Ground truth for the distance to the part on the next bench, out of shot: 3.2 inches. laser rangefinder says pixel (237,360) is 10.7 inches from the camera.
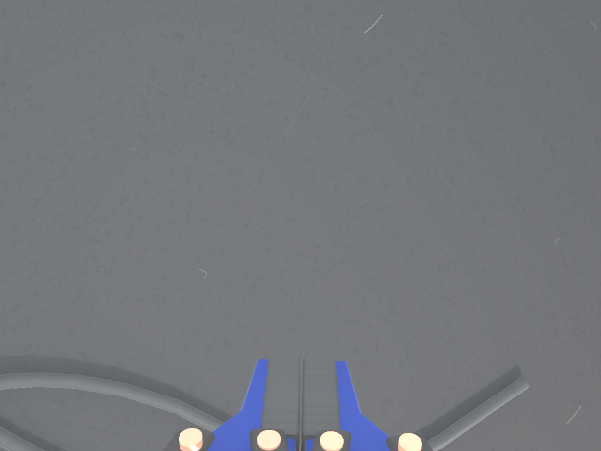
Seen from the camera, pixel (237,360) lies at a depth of 10.7 inches.
